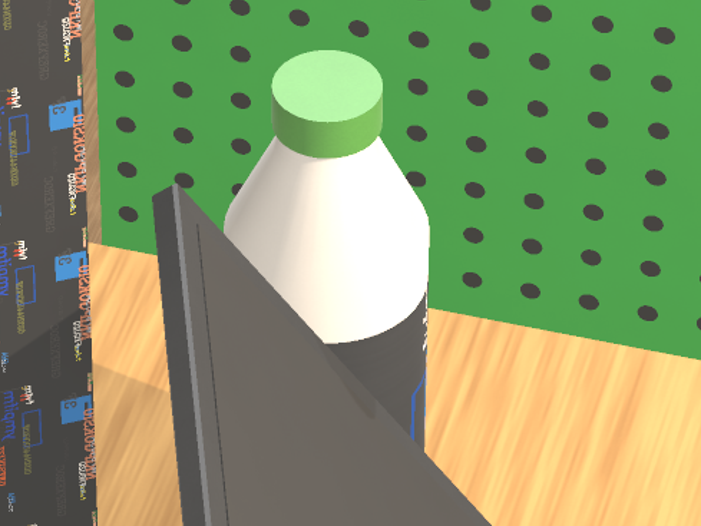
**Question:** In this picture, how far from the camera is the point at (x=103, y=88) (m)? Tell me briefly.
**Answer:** Depth: 2.05 meters.

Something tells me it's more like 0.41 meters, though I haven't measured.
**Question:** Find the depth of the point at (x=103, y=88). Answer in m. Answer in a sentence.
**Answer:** The depth is 2.05 meters.

